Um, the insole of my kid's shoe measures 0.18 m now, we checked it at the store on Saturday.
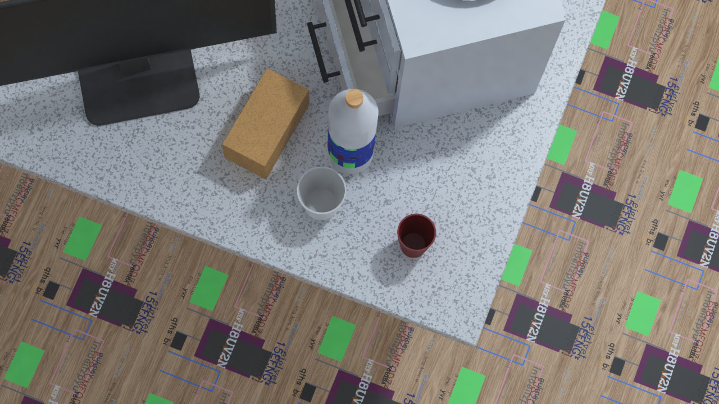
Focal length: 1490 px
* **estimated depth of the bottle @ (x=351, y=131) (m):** 2.61
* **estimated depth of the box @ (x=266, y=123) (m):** 2.77
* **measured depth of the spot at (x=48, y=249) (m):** 3.66
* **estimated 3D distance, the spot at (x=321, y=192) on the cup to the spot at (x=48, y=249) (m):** 1.09
